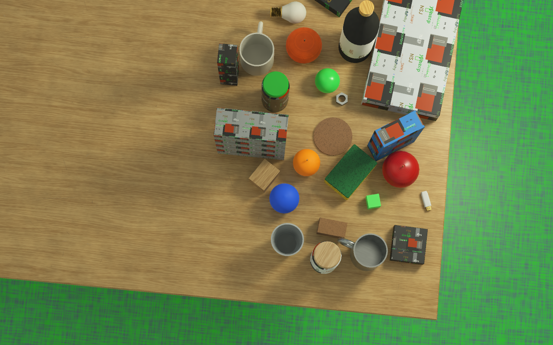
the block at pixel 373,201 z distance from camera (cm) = 251
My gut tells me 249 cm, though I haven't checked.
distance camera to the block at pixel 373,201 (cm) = 251
